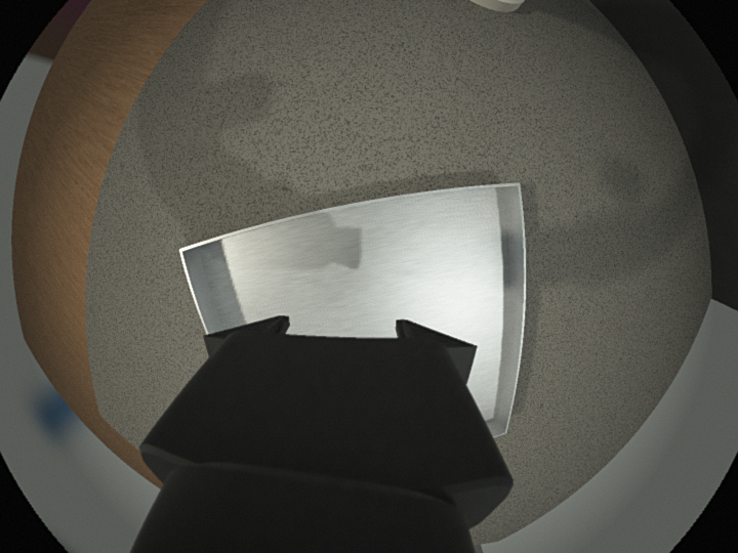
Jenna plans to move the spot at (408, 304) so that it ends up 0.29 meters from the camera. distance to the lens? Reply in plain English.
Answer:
The spot at (408, 304) sits 0.201 meters from the camera.
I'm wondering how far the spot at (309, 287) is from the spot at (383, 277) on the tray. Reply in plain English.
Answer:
In the real scene, the spot at (383, 277) on the tray and the spot at (309, 287) are separated by 0.059 meters, point to point.
